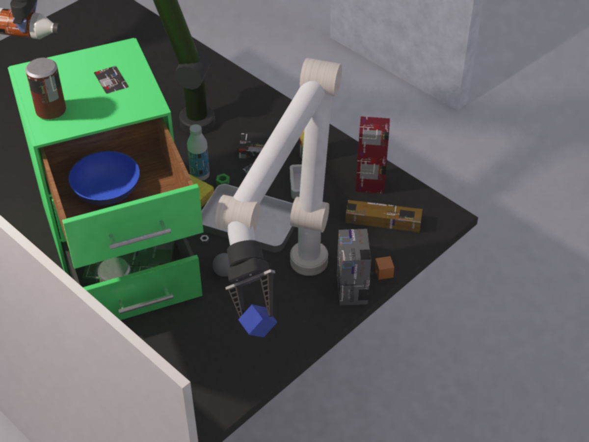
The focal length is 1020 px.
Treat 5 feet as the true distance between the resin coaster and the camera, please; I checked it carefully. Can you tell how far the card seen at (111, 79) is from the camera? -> The card seen at (111, 79) sits about 8 feet away.
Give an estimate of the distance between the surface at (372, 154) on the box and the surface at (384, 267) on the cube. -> The distance is about 1 foot.
